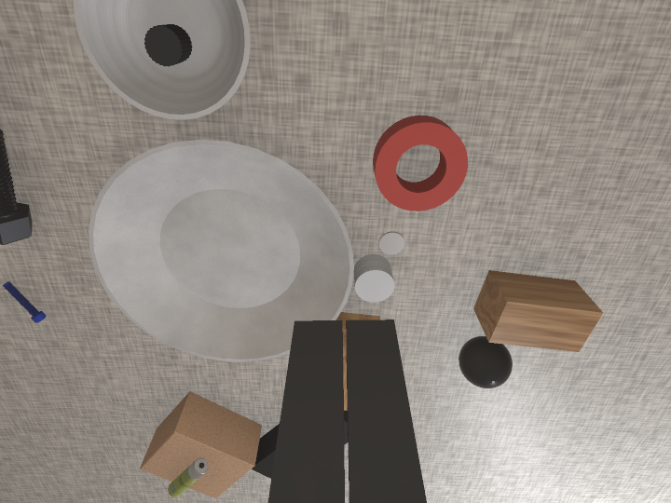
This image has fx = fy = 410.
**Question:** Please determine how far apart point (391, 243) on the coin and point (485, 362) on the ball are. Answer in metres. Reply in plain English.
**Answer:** That's roughly 0.123 metres.

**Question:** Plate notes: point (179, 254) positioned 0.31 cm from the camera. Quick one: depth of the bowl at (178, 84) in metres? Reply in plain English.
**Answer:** Roughly 0.245 metres.

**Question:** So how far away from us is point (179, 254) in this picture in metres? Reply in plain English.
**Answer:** About 0.31 metres, going by the photo. Is 0.31 cm a typo?

